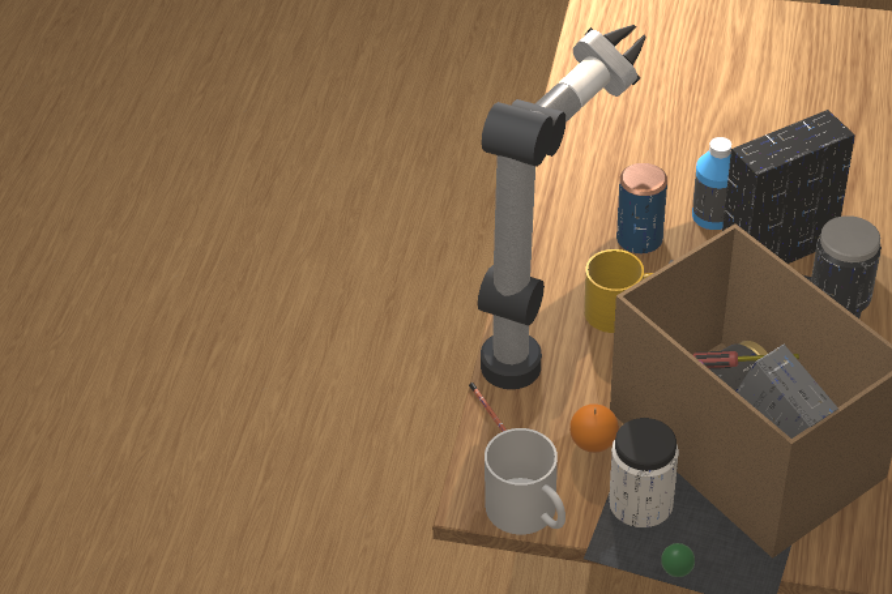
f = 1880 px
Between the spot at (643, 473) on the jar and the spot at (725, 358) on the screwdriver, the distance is 0.21 m.
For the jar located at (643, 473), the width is 0.08 m.
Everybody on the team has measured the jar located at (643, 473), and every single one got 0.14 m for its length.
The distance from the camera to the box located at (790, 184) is 2.51 m.
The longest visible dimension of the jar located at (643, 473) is 0.14 m.
